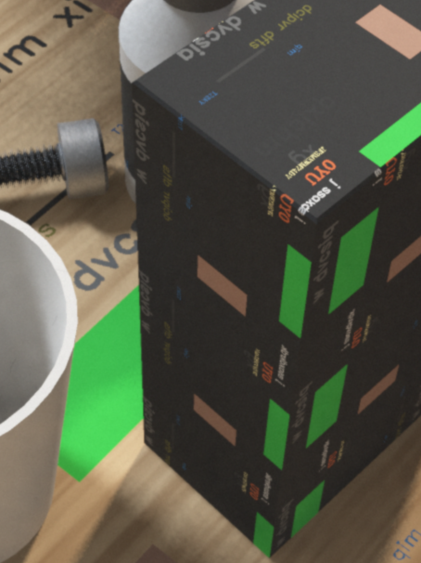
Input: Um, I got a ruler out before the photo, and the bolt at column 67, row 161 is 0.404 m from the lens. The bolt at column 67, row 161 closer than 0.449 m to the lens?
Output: Yes.
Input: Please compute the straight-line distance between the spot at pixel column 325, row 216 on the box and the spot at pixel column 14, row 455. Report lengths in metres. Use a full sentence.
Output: Measured in 3D, the distance from the spot at pixel column 325, row 216 on the box to the spot at pixel column 14, row 455 is 0.099 m.
